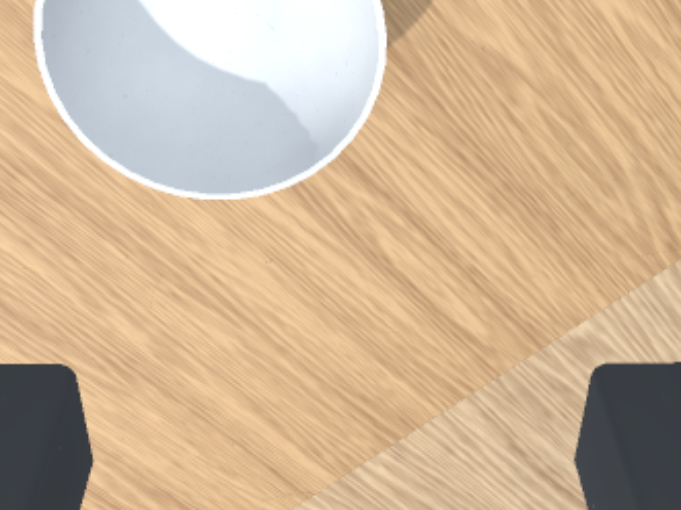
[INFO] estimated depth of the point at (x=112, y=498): 22.9 inches.
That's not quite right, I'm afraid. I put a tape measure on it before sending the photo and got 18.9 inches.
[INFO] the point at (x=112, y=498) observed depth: 18.9 inches.
